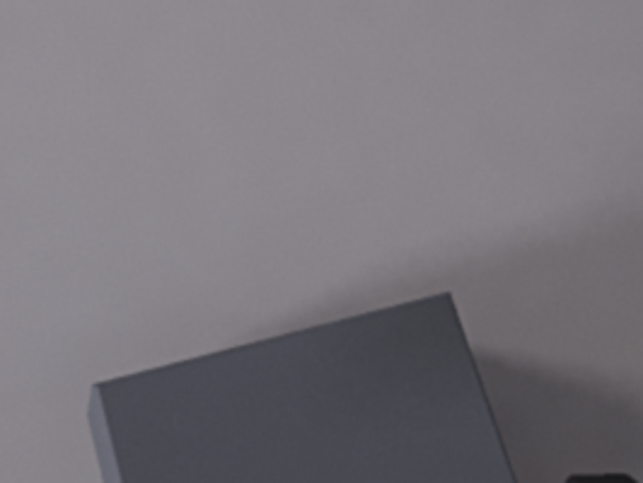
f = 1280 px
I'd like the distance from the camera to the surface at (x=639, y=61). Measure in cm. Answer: The camera is 26.5 cm from the surface at (x=639, y=61).
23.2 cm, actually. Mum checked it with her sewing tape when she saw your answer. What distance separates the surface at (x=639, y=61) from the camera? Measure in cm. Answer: The depth is 23.2 cm.
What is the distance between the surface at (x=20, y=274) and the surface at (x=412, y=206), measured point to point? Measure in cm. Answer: Straight line: 6.5 cm.
